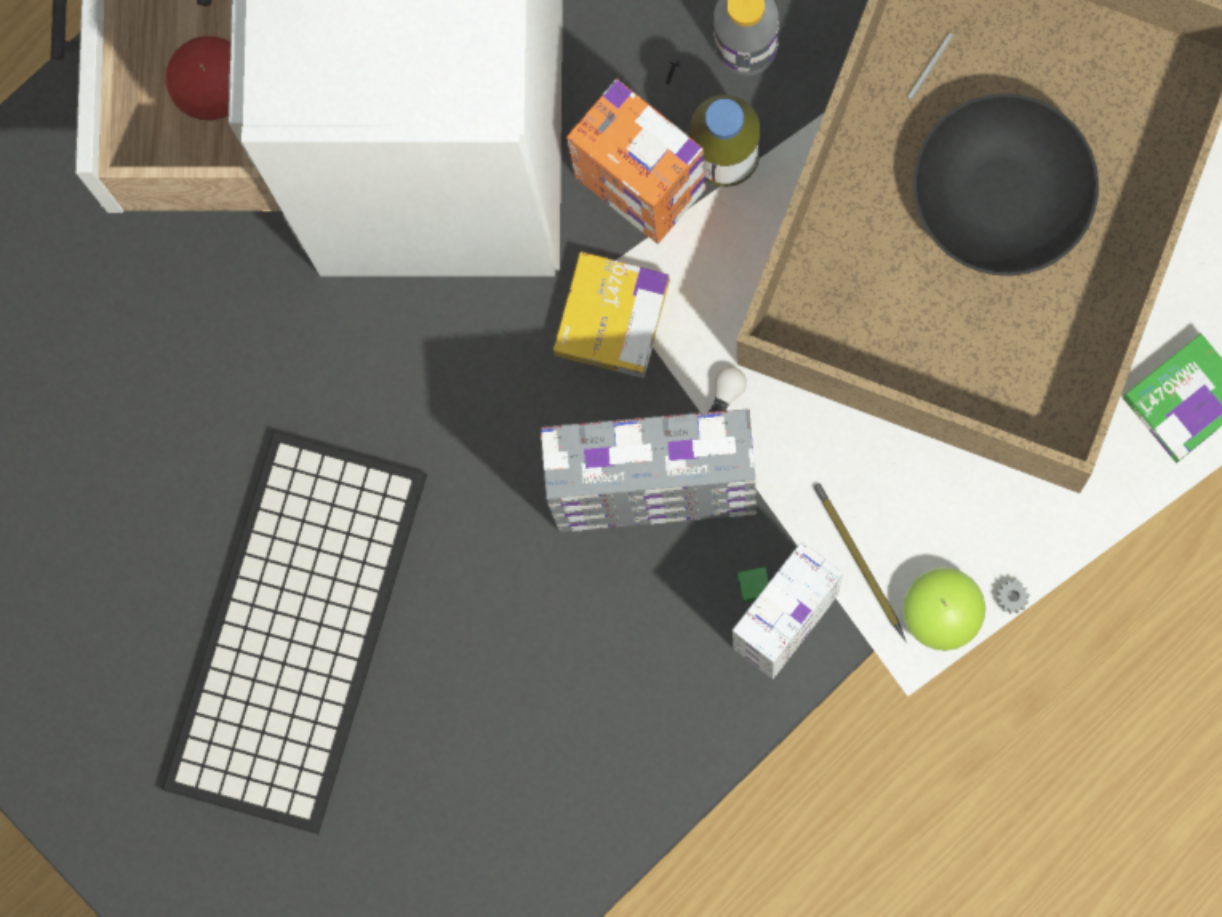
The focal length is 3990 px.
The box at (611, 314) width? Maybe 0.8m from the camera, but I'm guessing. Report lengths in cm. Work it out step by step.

Distance from the camera ≈ 325.8 cm
Endpoints: (566, 302), (655, 326)
Apparent size = sqrt((655 - 566)^2 + (326 - 302)^2) = 92 px
True size = distance from the camera * apparent size / focal length = 325.8 * 92 / 3990 = 7.5 cm
